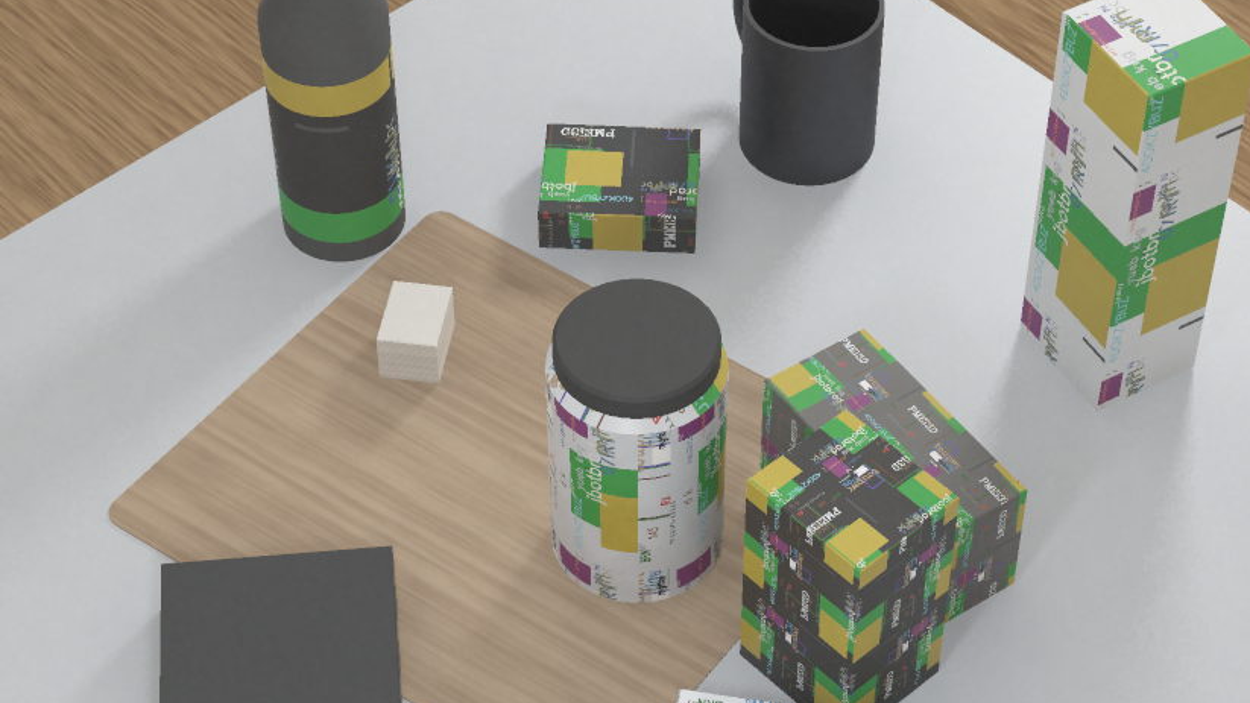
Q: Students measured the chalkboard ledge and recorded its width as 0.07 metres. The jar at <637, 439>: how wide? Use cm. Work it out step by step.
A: Distance from the camera ≈ 141.7 cm
Endpoints: (549, 440), (725, 440)
Span in the image = 725 − 549 = 176 px
Focal length ≈ 2990 px
Real span = distance from the camera × span in the image / focal length = 141.7 × 176 / 2990 = 8.3 cm
